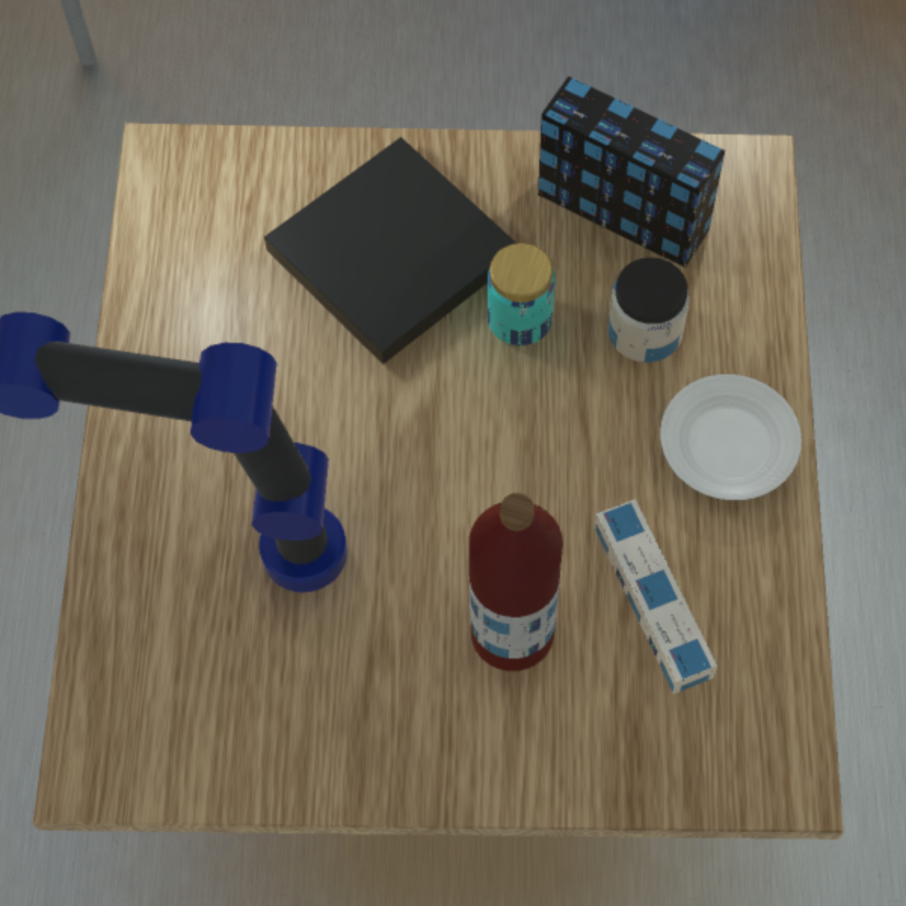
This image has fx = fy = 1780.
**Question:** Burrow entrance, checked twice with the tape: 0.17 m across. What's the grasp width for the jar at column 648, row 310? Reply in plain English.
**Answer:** The span of the jar at column 648, row 310 from edge to edge is 0.08 m.

